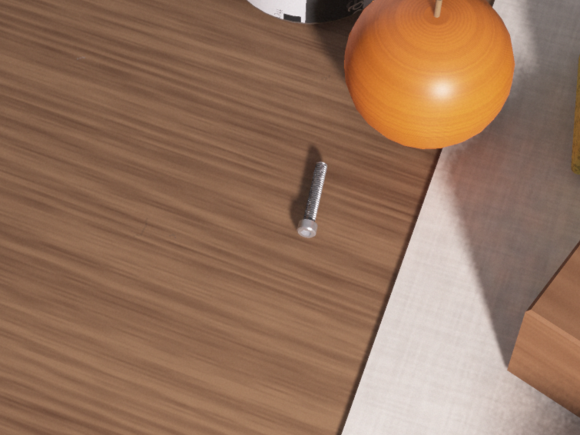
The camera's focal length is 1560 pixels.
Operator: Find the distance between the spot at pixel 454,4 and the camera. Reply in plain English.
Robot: Approximately 608 mm.
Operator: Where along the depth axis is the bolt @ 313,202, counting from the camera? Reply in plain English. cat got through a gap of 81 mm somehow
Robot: Estimated at 628 mm.
